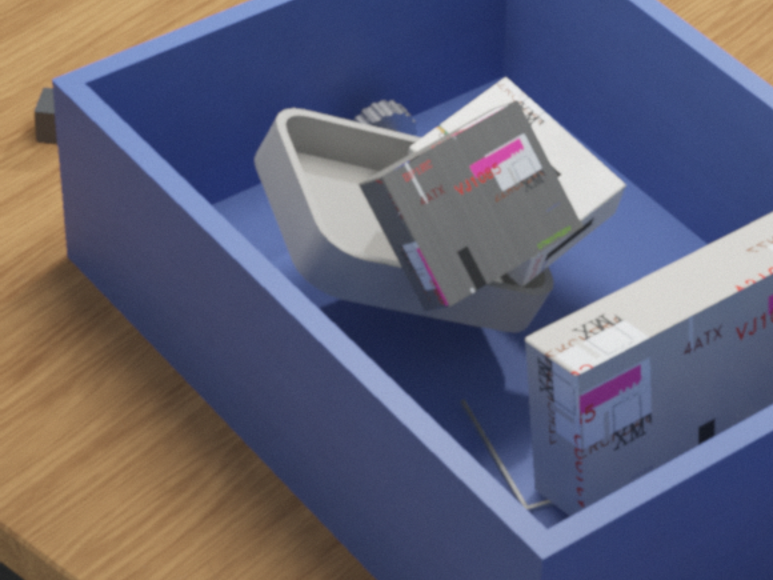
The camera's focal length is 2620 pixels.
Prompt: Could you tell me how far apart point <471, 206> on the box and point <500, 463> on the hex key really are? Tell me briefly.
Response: Estimated: 0.13 meters.

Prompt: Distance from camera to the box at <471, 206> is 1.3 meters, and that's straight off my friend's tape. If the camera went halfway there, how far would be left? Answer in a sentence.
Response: It works out to 0.65 meters.

